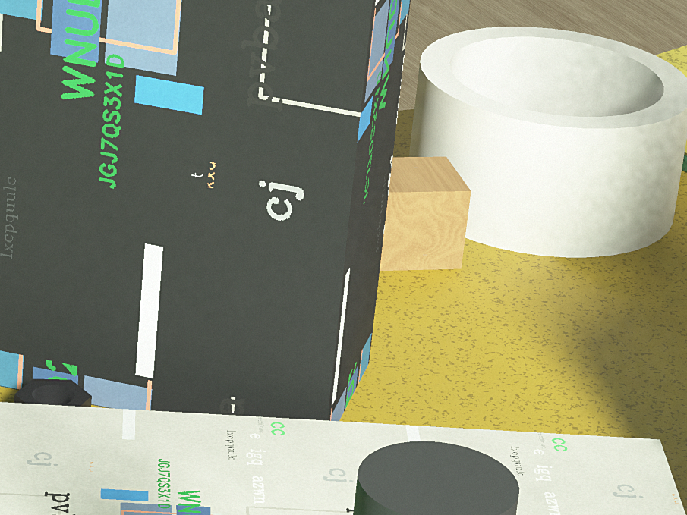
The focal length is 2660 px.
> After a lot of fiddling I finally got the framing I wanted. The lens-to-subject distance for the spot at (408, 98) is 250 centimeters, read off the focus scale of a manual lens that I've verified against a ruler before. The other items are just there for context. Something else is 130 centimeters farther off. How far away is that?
380 centimeters
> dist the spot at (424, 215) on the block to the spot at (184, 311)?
10.4 centimeters
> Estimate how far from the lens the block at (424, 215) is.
64.3 centimeters
